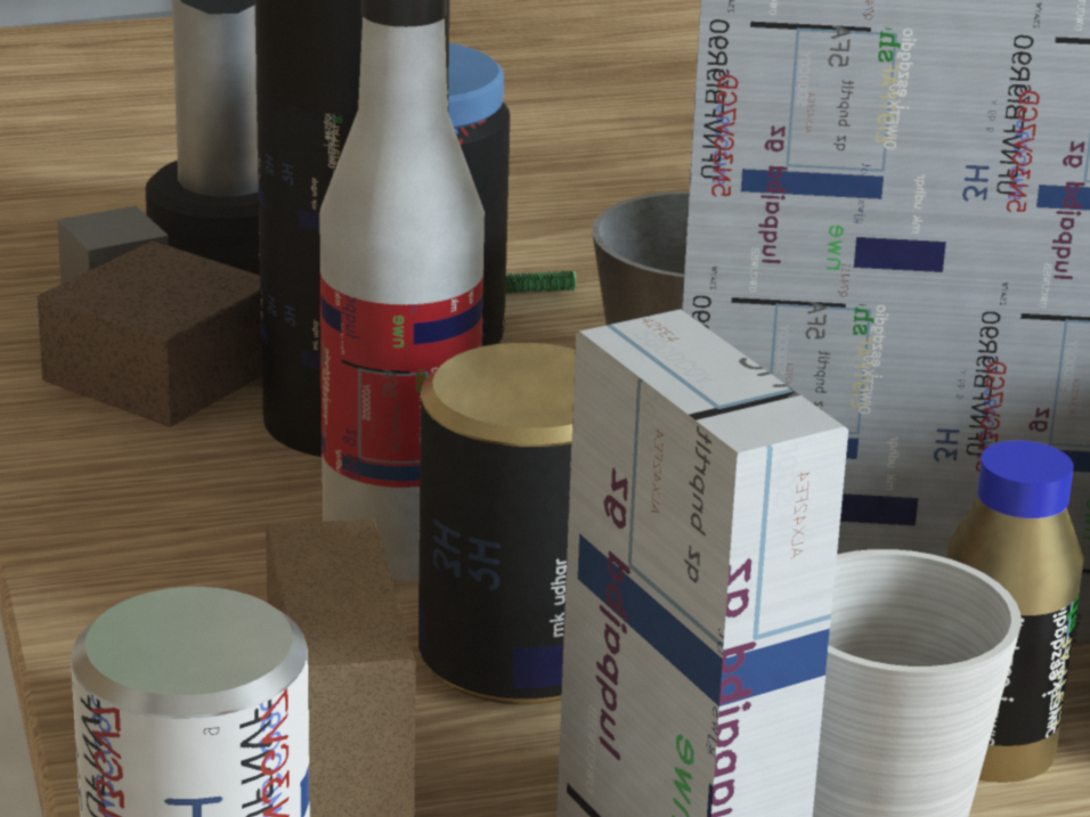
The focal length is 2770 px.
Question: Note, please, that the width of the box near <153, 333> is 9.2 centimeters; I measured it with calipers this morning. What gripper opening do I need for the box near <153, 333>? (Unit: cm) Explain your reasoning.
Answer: Real span ≈ 9.2 cm (from the question)
Answer: 9.2 cm
